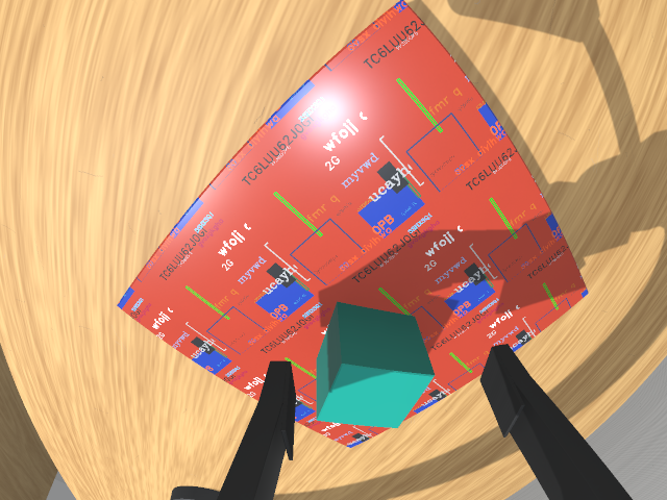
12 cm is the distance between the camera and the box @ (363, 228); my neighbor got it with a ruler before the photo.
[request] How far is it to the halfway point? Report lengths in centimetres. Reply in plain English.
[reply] Going by the figure you gave, it's 6 cm.
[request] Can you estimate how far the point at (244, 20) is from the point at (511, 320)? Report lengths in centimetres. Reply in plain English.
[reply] It comes to 16.5 cm.
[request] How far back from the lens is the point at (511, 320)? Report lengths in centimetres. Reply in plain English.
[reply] The camera is 14.5 cm from the point at (511, 320).
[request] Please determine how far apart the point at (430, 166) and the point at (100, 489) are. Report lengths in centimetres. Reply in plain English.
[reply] It comes to 49.6 cm.
